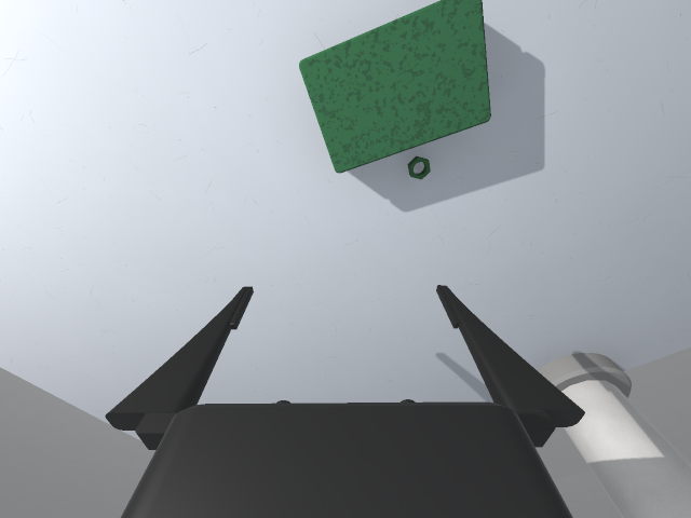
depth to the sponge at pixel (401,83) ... 14.2cm.
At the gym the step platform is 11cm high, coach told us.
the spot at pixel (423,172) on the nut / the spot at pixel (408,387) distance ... 22.8cm.
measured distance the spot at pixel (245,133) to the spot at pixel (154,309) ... 18cm.
